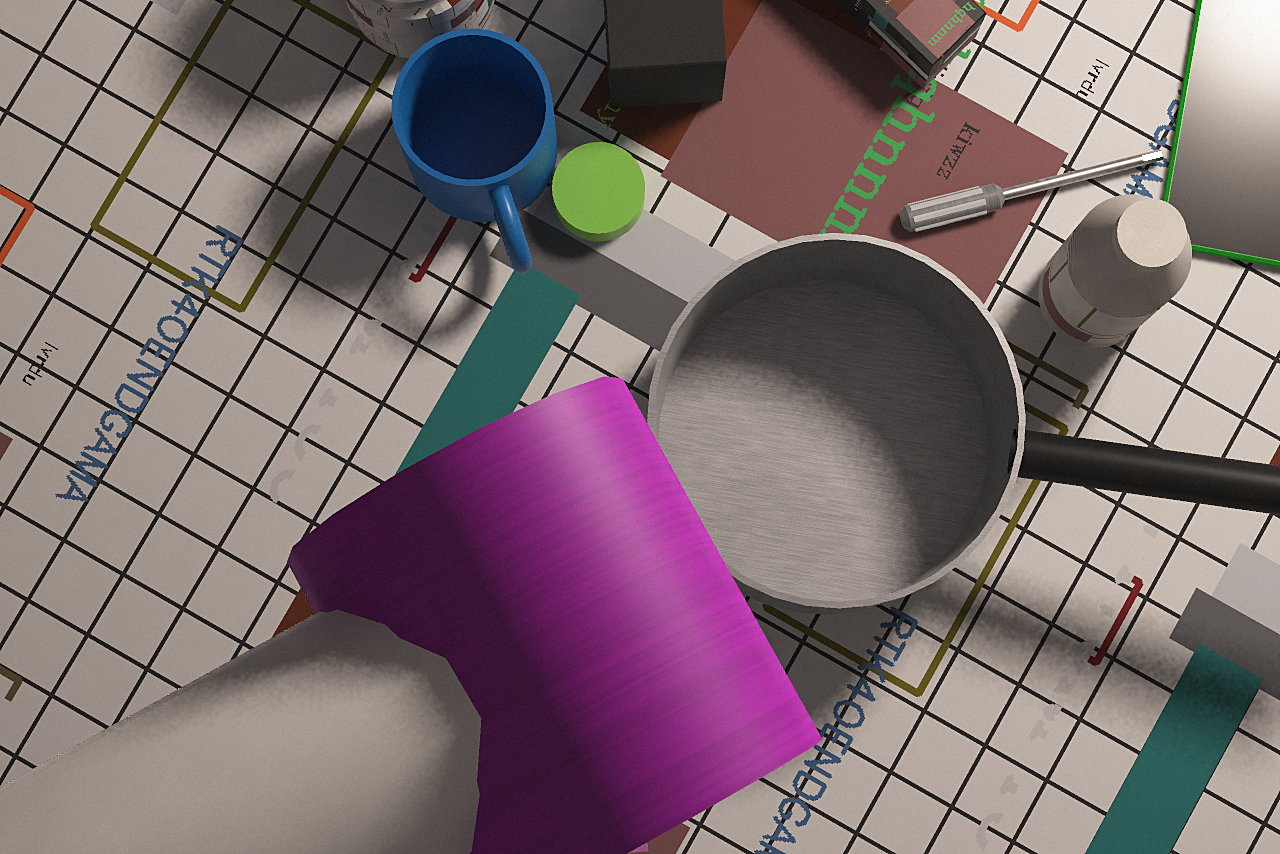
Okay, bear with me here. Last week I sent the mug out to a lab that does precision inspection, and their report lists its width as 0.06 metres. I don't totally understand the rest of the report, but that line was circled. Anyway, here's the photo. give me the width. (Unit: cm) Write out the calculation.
Real size = 6.0 cm (as stated)
Answer: 6.0 cm
